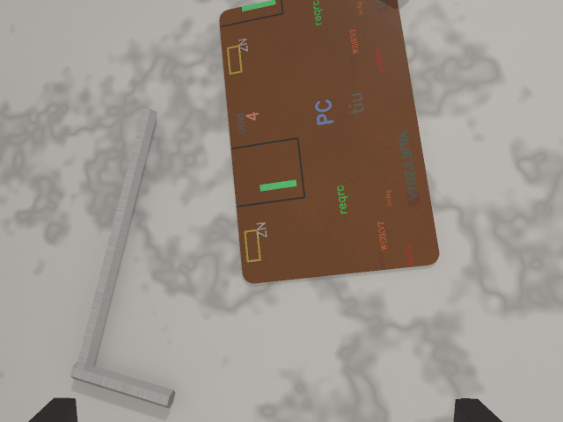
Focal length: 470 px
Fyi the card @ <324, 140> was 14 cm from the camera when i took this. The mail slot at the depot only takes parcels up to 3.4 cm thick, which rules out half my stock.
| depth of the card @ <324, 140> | 14 cm. |
